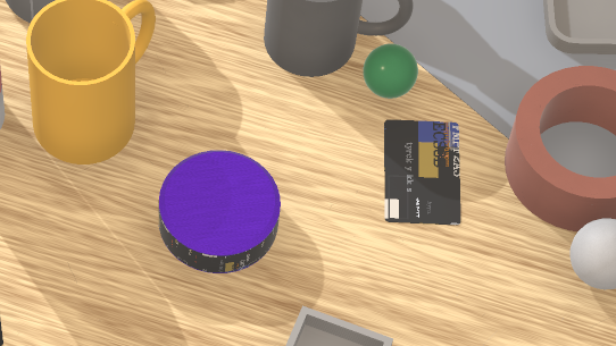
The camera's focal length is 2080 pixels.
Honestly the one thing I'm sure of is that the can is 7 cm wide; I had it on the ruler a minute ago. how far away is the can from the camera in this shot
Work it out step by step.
Actual span = 7.0 cm (as stated)
Edge pixels: (158, 211), (279, 211)
Apparent span = 279 - 158 = 121 px
Depth = focal length * actual span / apparent span = 2080 * 7.0 / 121 = 120.3 cm
